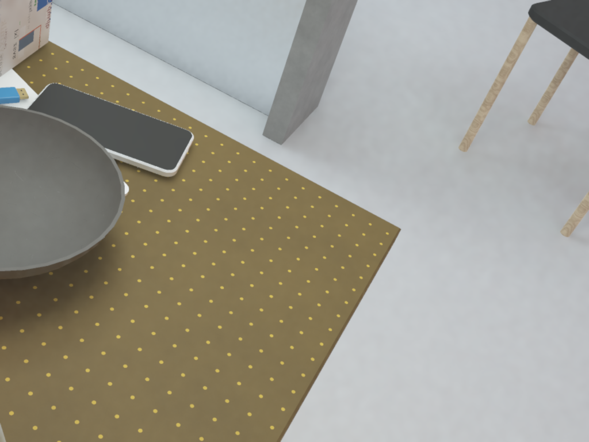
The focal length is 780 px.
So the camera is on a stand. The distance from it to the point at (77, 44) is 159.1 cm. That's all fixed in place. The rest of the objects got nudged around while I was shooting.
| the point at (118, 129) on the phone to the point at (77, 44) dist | 110 cm |
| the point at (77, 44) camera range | 159.1 cm |
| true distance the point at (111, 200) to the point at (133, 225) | 3.5 cm |
